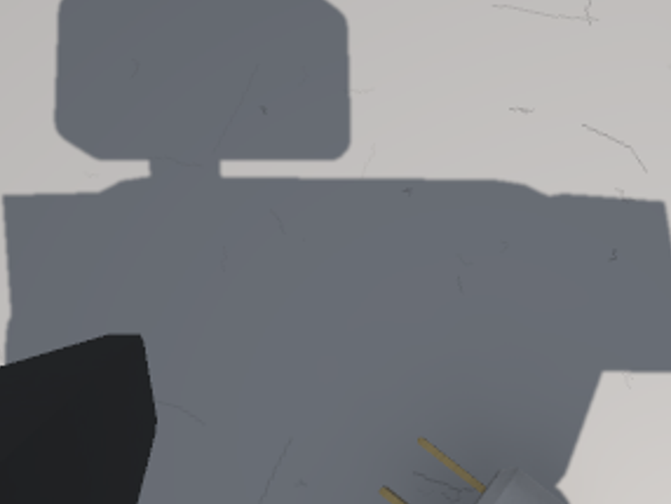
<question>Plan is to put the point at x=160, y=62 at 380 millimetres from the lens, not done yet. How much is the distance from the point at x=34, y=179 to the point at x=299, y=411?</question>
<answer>85 millimetres.</answer>
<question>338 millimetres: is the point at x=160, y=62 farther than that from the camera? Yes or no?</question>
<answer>No.</answer>
